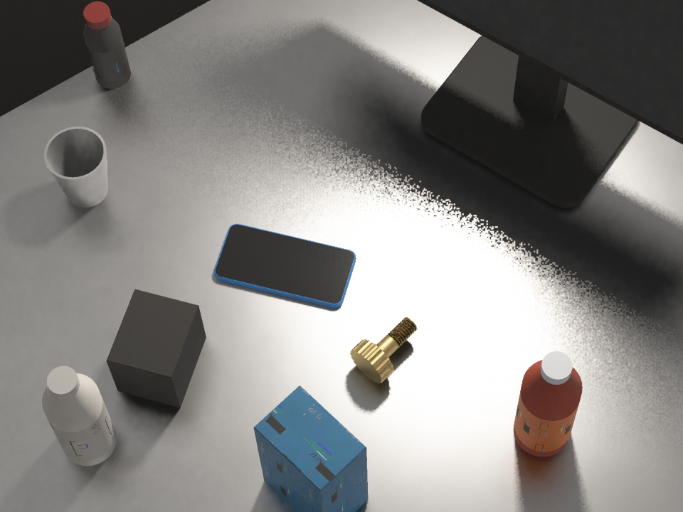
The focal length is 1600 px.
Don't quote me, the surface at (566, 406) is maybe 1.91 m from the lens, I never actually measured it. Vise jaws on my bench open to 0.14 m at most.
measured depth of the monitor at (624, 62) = 1.67 m
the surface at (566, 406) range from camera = 1.58 m
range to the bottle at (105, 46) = 1.84 m
